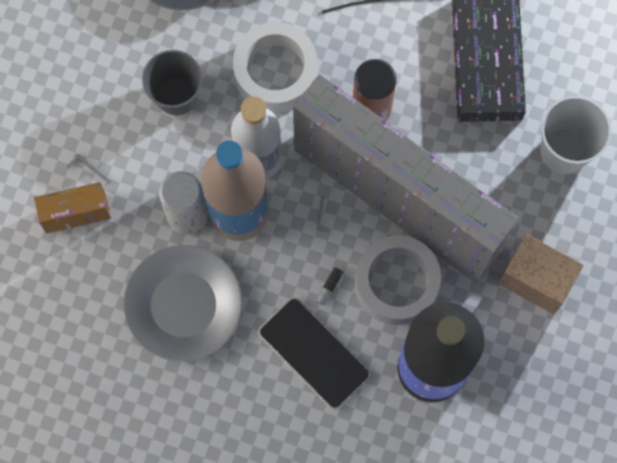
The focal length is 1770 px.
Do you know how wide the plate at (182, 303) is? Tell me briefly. Around 0.15 m, I'd say.
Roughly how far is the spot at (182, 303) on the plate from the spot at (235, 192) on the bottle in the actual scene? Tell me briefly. Approximately 0.24 m.
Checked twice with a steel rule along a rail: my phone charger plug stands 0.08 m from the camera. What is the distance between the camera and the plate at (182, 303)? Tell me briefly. Approximately 2.26 m.
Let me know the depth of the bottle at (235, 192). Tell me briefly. The camera is 2.07 m from the bottle at (235, 192).
